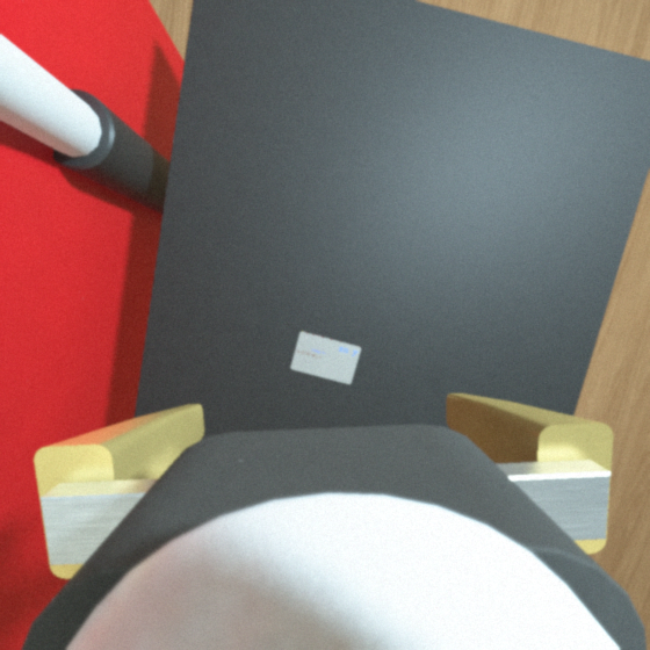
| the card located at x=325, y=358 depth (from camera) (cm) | 40.9 |
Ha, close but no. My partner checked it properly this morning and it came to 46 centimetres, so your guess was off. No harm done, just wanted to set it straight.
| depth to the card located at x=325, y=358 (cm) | 46 |
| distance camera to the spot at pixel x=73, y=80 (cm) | 40.5 |
